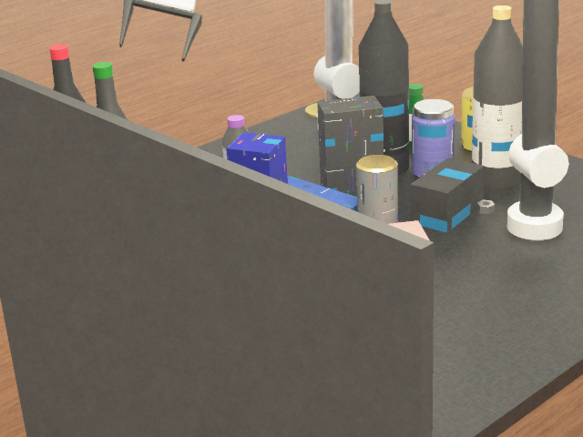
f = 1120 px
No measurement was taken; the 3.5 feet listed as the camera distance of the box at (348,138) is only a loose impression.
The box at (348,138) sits 6.2 feet from the camera.
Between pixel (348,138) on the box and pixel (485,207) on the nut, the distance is 0.8 feet.
